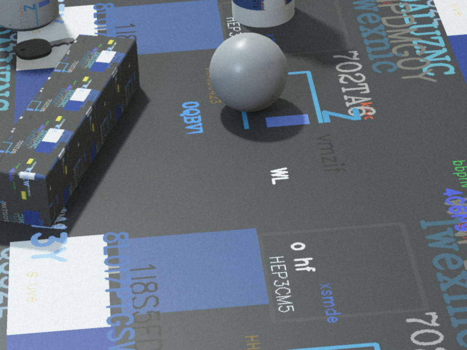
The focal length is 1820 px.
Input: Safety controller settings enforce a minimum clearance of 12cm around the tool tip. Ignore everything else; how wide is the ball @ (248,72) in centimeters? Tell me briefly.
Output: 6cm
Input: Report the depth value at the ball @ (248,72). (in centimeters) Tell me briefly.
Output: Roughly 128cm from the viewpoint.
